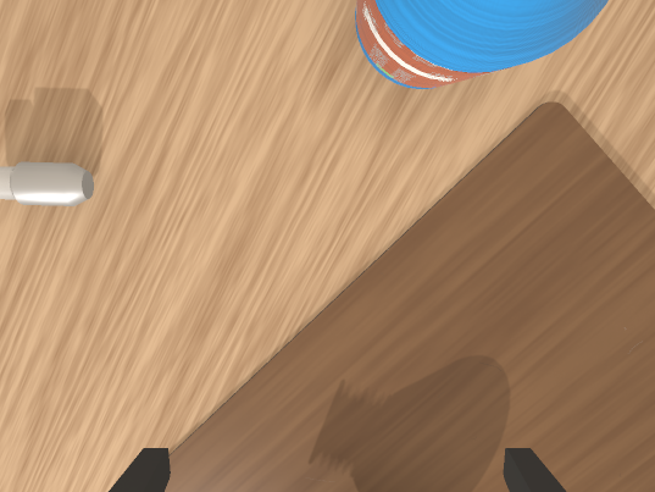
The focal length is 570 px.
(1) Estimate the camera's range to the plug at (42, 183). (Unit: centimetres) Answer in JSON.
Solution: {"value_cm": 25.9}
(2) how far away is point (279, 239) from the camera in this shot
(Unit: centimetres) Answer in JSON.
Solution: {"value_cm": 28.4}
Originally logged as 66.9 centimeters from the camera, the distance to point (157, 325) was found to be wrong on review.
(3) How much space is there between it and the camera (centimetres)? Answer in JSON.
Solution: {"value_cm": 29.5}
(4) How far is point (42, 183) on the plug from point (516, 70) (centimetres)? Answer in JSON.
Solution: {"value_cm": 22.4}
